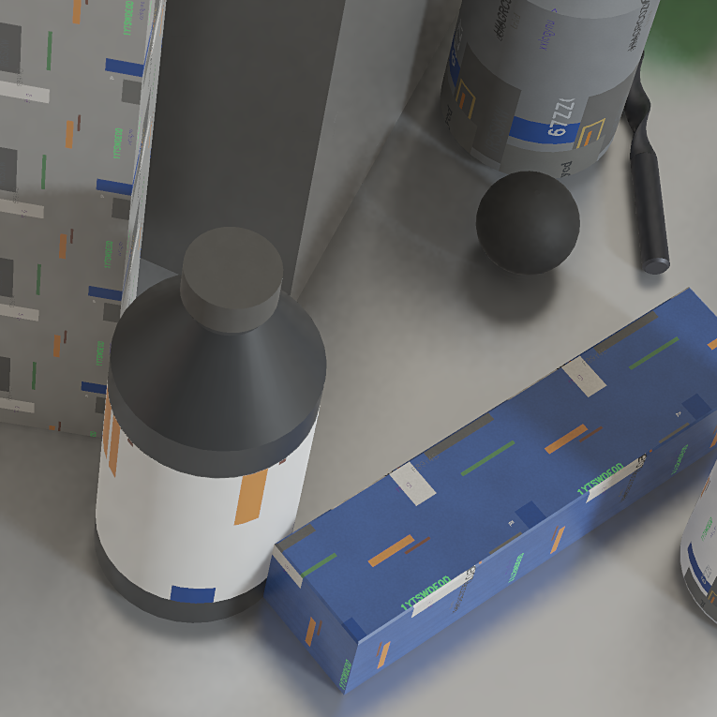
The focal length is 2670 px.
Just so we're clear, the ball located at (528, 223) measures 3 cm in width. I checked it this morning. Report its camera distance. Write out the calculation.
Real size = 3.0 cm (from the question)
Edges: (476, 223), (579, 223)
Size in pixels = 579 − 476 = 103 px
Distance = focal length × real size ÷ size in pixels = 2670 × 3.0 ÷ 103 = 77.8 cm
